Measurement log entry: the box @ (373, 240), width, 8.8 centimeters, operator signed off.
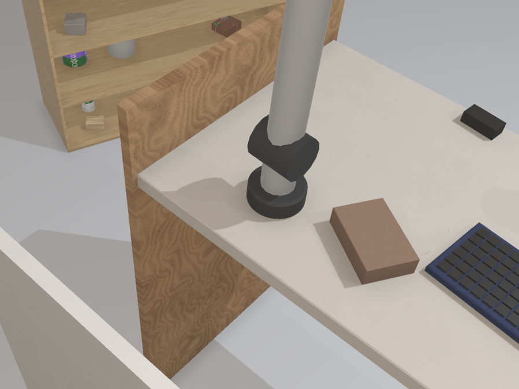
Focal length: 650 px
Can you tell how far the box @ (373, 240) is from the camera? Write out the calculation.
True span ≈ 8.8 cm (given)
Endpoints: (346, 254), (399, 226)
Span in the image = √((399 − 346)² + (254 − 226)²) = 60 px
Distance from the camera = focal length × true span / span in the image = 650 × 8.8 / 60 = 95.3 cm
